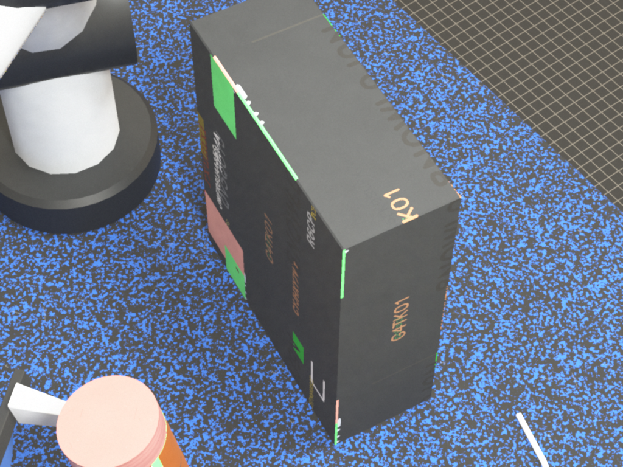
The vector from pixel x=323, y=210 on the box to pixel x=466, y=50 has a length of 1.634 m.
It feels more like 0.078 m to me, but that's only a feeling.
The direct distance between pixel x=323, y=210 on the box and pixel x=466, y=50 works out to 1.634 m.
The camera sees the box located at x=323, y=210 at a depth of 0.688 m.
